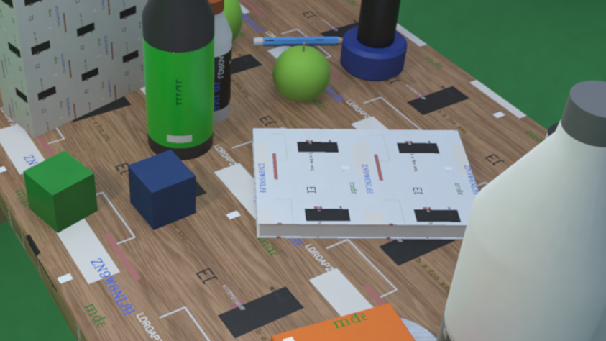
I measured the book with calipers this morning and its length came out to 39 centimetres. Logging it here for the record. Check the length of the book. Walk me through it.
Real size ~ 39.0 cm (from the question)
Answer: 39.0 cm
